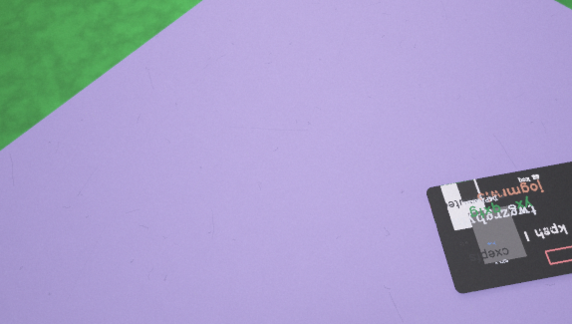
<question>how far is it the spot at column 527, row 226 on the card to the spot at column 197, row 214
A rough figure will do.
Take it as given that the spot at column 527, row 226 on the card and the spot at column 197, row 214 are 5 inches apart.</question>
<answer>5 inches</answer>
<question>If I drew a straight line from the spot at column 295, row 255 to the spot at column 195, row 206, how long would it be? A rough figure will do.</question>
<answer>2 inches</answer>
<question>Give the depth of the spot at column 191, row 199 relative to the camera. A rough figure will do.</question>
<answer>7 inches</answer>
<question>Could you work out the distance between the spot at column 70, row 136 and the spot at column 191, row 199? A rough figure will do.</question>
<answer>3 inches</answer>
